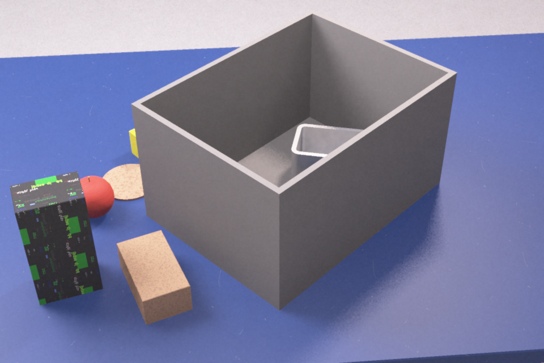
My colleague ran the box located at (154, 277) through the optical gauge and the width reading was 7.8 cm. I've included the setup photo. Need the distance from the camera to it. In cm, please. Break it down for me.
Real size = 7.8 cm (from the question)
Edges: (129, 287), (179, 265)
Size in the image = sqrt((179 - 129)**2 + (287 - 265)**2) = 55 px
Focal length ~ 820 px
Distance from the camera = focal length * real size / size in the image = 820 * 7.8 / 55 = 116.3 cm
